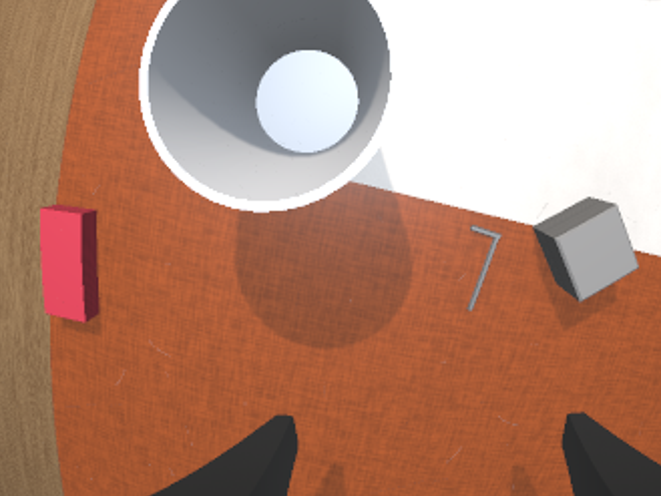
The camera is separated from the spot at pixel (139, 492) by 30 cm.
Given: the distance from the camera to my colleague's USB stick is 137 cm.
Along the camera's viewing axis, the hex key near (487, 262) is 24 cm out.
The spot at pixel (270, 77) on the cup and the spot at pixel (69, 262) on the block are 15 cm apart.
